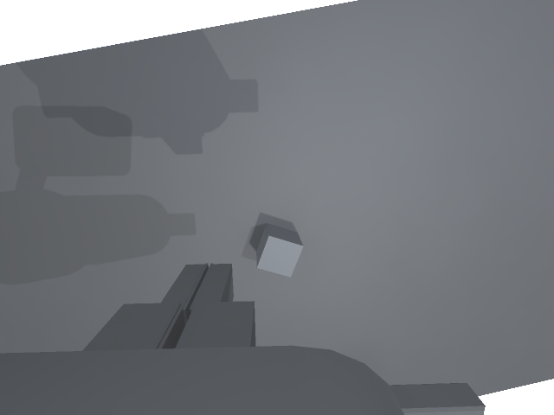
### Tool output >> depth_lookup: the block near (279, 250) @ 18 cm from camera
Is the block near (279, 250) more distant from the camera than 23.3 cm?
No

